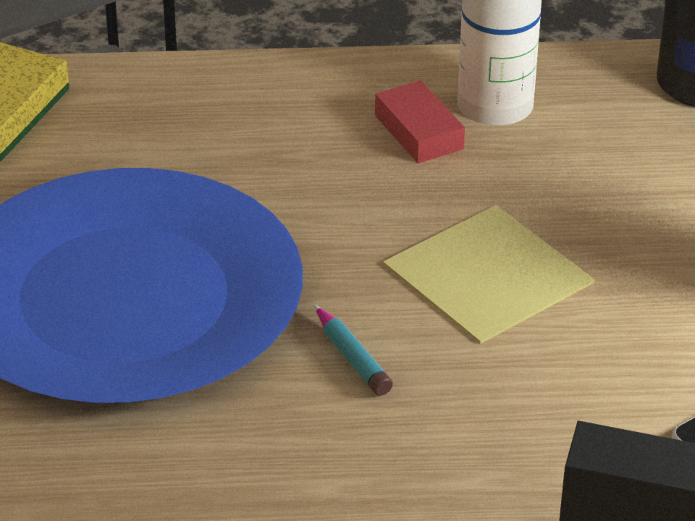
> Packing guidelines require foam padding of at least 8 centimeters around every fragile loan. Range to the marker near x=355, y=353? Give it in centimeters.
147 centimeters
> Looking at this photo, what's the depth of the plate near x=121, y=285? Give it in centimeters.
153 centimeters
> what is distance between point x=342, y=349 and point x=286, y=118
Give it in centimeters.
28 centimeters
